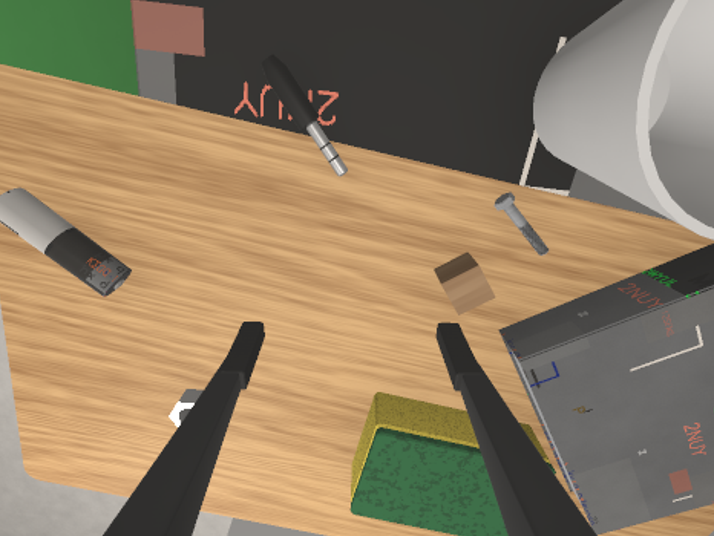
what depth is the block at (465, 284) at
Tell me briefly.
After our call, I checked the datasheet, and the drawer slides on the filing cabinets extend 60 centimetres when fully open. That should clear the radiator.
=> 19.6 centimetres from the camera.
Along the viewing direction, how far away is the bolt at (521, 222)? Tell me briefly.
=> Its depth is about 19.8 centimetres.
